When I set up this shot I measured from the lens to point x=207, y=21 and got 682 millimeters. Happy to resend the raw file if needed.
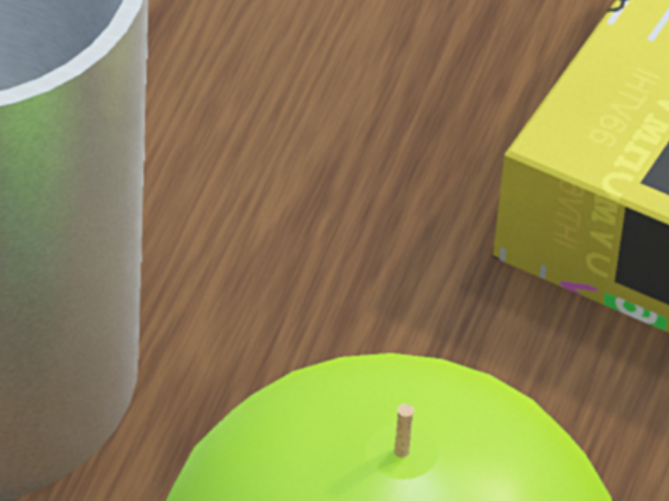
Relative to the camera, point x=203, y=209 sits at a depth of 656 millimeters.
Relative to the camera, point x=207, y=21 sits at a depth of 682 millimeters.
